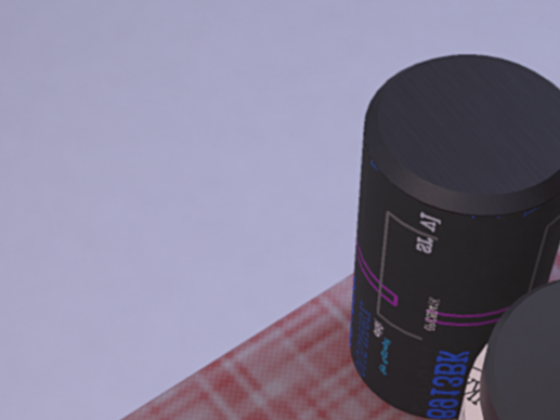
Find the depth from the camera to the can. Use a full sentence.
The camera sees the can at a depth of 317 mm.
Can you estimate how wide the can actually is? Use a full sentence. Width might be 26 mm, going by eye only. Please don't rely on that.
The physical width of the can comes out to 63 mm.
